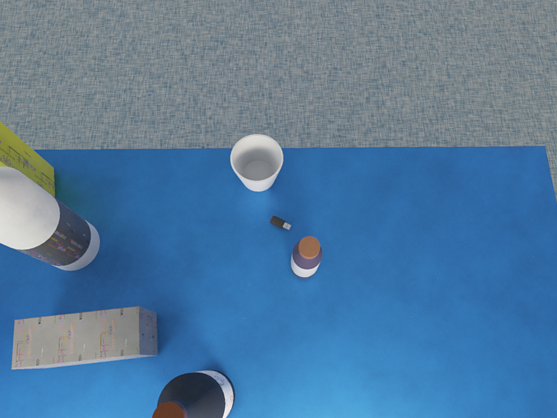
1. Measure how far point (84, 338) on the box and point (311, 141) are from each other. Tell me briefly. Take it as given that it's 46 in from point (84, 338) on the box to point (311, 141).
Straight line: 46 in.
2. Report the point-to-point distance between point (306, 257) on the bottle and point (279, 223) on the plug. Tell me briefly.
Straight line: 5.9 in.
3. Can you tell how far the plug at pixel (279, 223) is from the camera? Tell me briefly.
31.4 in.
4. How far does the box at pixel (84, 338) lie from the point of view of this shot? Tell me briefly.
It's 25.5 in away.
